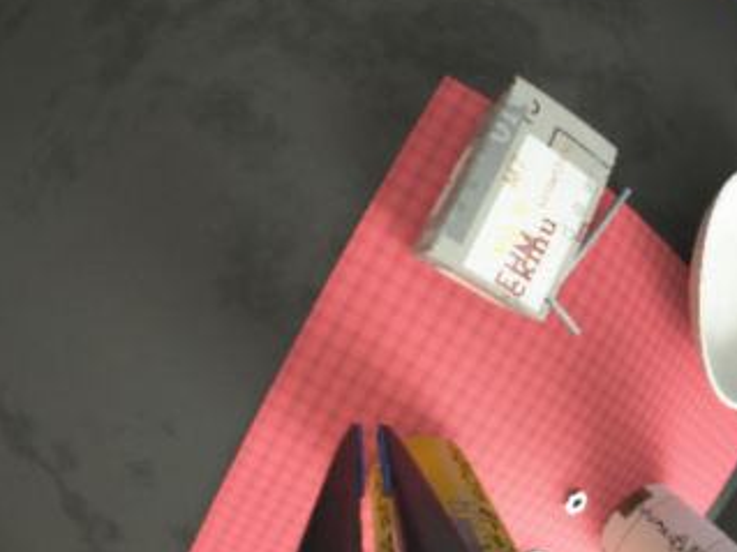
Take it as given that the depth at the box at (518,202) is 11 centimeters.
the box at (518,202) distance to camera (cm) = 11
